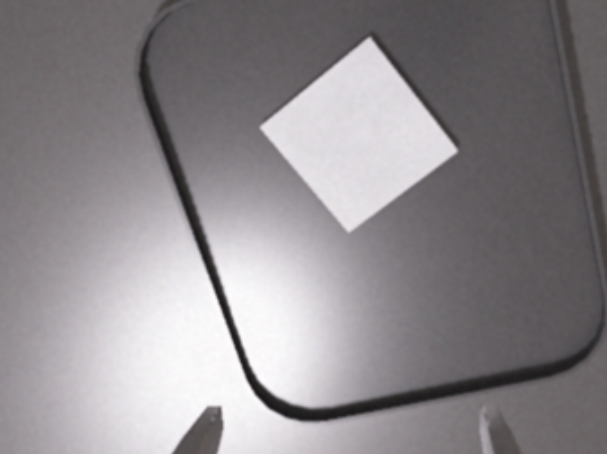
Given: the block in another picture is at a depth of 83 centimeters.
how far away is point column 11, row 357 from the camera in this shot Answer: 49.6 centimeters.
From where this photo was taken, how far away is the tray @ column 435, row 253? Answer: 43.4 centimeters.
